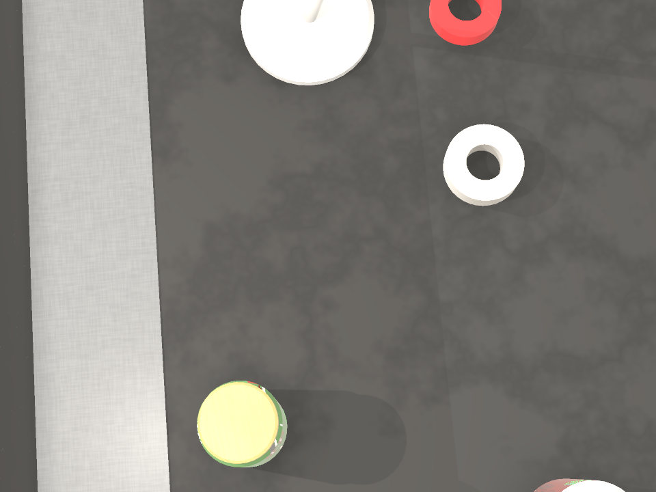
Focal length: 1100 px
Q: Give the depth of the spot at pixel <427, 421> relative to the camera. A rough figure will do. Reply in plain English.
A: Close to 0.92 m.
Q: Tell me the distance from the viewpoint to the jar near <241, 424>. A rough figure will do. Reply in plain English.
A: I'd say 0.81 m.
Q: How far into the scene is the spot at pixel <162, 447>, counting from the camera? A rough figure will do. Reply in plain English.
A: Maybe 1.68 m.
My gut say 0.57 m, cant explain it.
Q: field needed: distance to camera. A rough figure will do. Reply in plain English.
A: That's 1.68 m.
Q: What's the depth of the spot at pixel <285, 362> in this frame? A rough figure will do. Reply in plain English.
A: Approximately 0.93 m.
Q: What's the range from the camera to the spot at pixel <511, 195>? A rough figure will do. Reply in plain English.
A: It's roughly 0.96 m from the lens.
